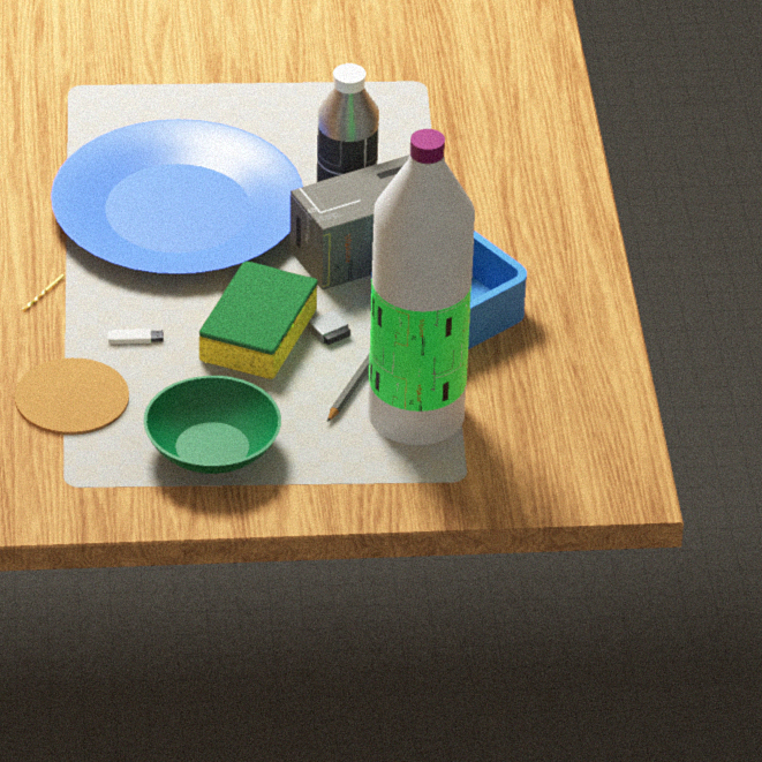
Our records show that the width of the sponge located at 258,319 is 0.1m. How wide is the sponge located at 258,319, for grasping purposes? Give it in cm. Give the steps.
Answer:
Real span = 10.0 cm, as given
There's nothing to calculate: the width is 10.0 cm.
